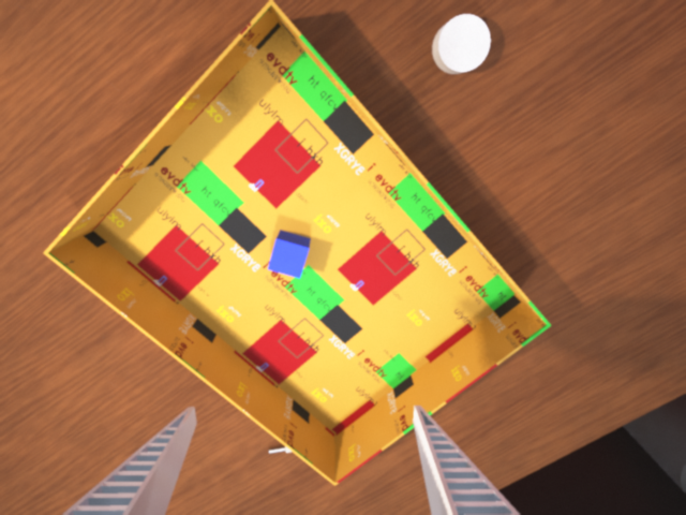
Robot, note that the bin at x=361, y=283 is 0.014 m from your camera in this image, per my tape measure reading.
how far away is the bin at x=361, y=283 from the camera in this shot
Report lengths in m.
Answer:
That 0.014 m doesn't fit this picture. I'd estimate 0.366 m.
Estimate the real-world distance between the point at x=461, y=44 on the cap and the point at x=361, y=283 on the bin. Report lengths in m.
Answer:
~0.198 m
